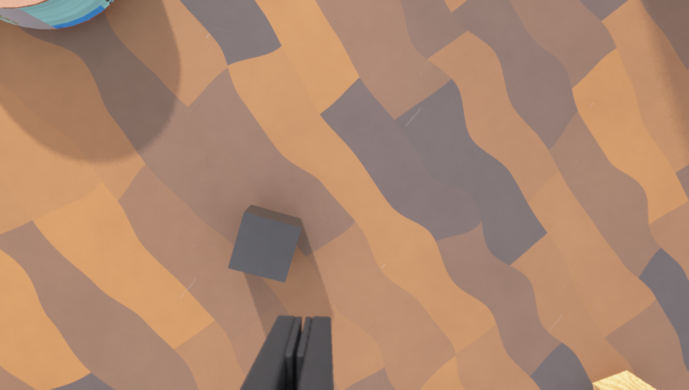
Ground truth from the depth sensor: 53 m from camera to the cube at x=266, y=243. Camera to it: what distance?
It looks closer to 0.178 m, so I'd double-check that 53 m.
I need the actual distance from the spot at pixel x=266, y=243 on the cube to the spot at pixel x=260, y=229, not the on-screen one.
0.007 m
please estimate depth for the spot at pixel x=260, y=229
0.177 m
